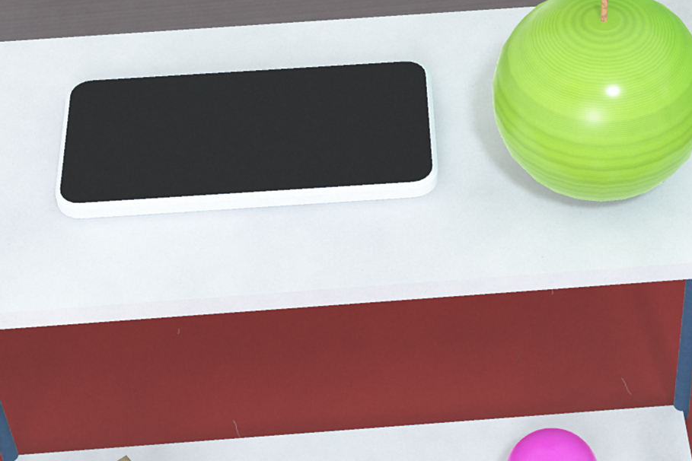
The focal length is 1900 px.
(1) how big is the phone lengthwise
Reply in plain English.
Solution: The span of the phone along its longest direction is 150 mm.
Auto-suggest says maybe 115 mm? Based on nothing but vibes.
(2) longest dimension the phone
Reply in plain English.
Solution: Along its longest axis, the phone measures 150 mm.
